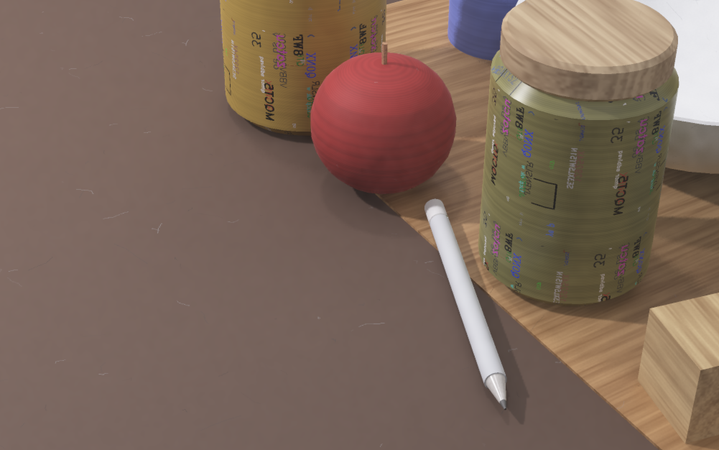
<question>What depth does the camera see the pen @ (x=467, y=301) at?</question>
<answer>0.529 metres</answer>
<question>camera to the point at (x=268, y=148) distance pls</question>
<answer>0.642 metres</answer>
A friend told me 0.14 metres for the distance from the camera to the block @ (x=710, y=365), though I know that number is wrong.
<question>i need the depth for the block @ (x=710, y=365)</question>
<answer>0.456 metres</answer>
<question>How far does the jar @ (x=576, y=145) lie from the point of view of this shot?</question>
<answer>0.488 metres</answer>
